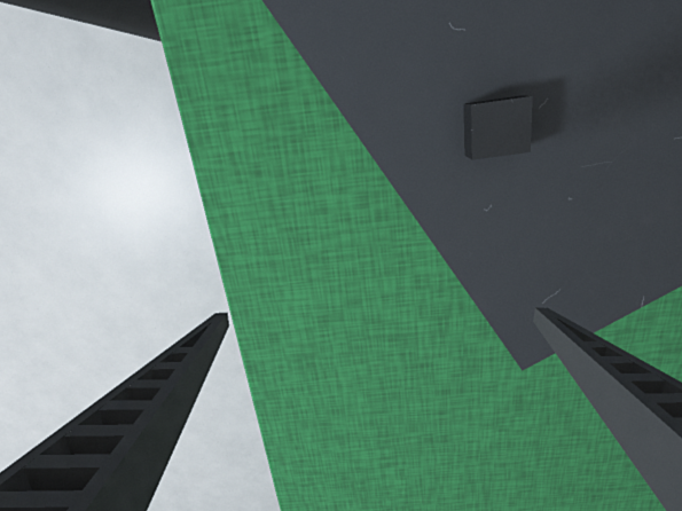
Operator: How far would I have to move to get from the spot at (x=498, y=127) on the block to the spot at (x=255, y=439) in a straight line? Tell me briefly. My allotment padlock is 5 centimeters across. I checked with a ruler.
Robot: About 116.4 centimeters apart.
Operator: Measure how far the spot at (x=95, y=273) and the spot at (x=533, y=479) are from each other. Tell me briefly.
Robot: About 98.6 centimeters.
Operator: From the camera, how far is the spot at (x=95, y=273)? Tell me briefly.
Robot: Approximately 96.7 centimeters.
